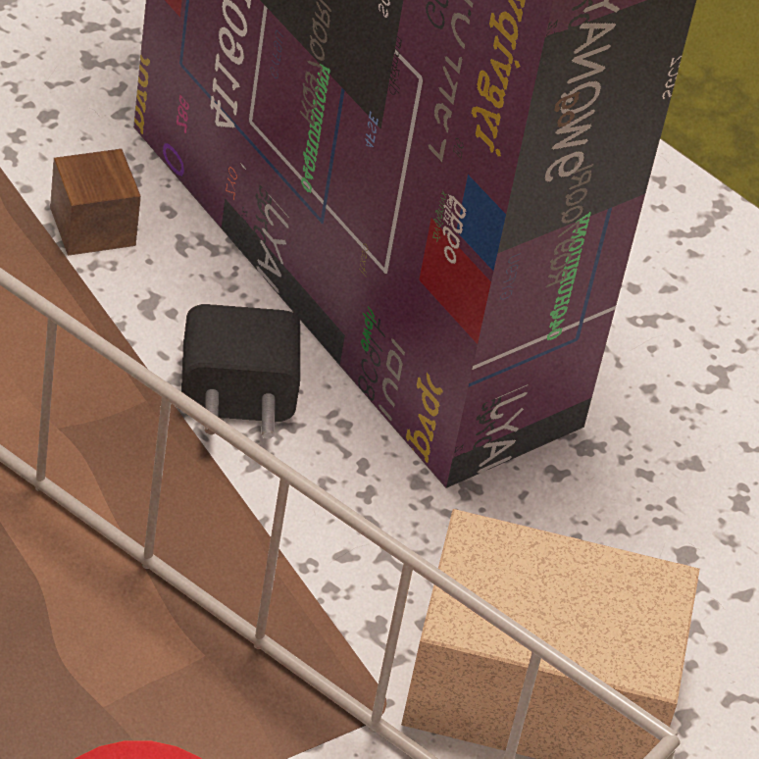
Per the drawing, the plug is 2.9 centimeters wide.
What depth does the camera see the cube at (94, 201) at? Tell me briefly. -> The camera is 78.6 centimeters from the cube at (94, 201).
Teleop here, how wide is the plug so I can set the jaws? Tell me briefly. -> It's 2.9 centimeters.
